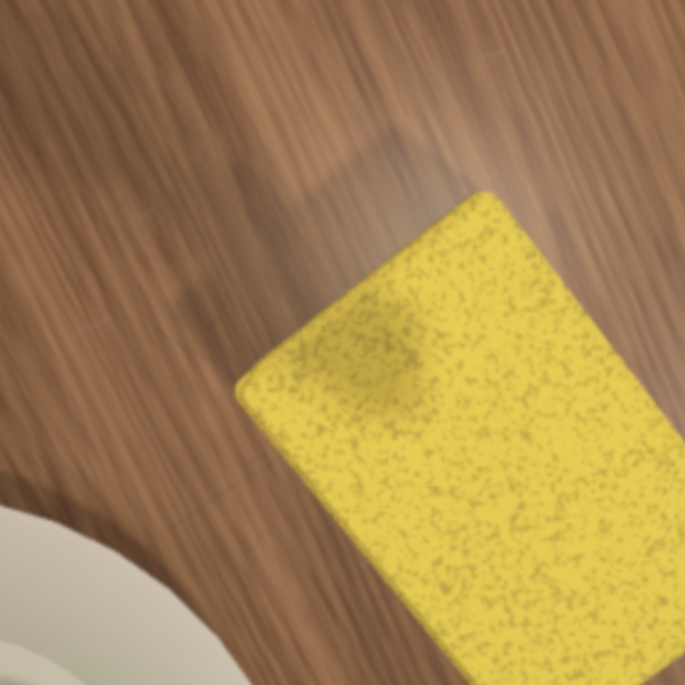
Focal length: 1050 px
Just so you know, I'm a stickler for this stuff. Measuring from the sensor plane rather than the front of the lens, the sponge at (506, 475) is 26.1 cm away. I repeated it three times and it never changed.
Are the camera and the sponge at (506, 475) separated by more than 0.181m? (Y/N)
Y

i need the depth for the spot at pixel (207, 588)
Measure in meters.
About 0.321m

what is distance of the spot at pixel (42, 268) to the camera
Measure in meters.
About 0.311m

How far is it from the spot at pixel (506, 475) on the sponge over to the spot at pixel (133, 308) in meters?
About 0.121m

